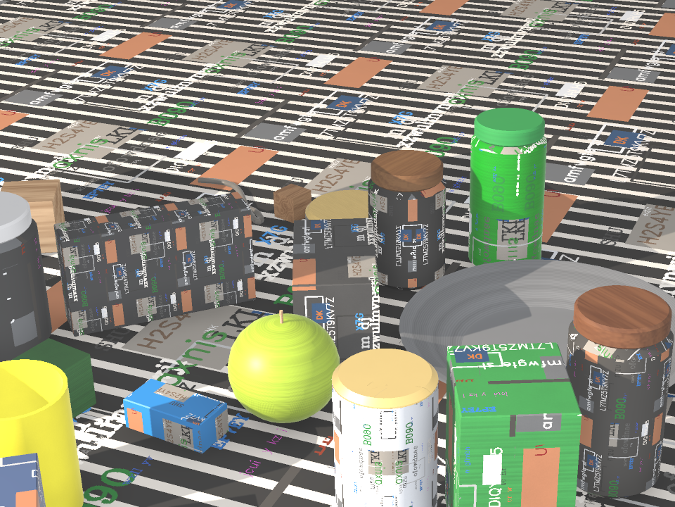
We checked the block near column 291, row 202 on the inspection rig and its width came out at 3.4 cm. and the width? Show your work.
Actual span = 3.4 cm (given)
So the width is 3.4 cm.
